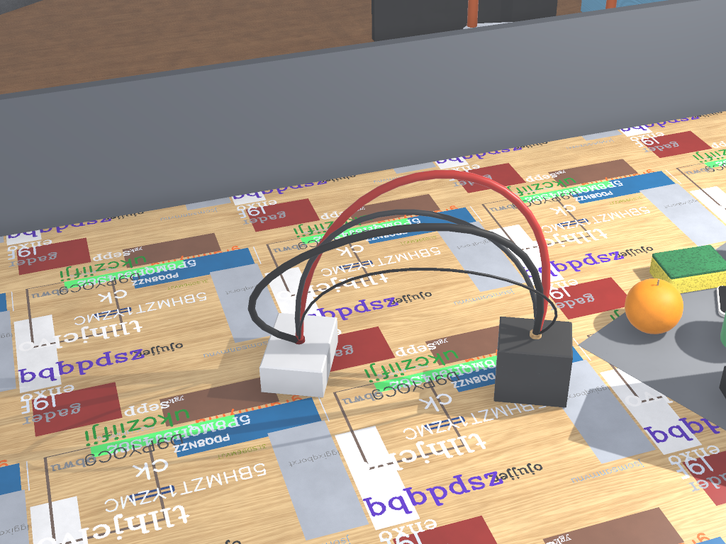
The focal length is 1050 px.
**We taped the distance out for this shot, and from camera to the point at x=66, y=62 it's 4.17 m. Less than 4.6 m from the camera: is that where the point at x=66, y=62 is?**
yes

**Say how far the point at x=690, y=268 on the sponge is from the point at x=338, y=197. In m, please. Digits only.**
0.66

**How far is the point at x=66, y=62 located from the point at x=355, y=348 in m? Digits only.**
2.94

